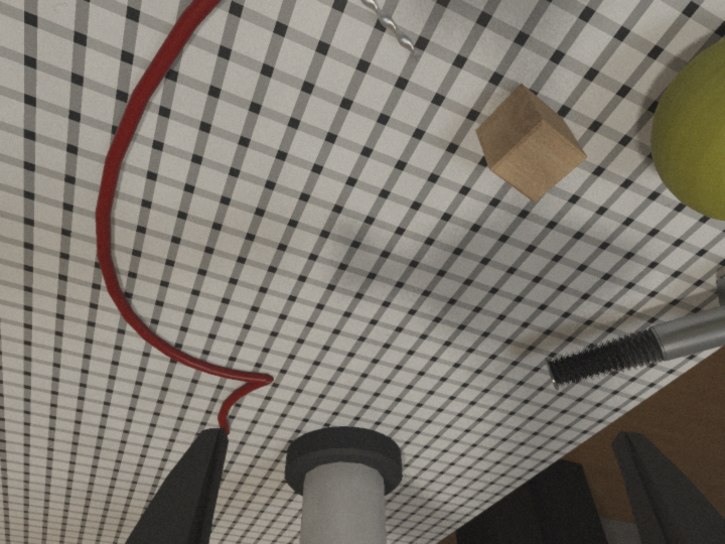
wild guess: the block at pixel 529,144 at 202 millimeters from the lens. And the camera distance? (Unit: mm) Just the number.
182
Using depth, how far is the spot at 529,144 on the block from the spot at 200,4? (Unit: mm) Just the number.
123
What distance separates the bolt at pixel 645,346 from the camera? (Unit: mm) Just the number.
268
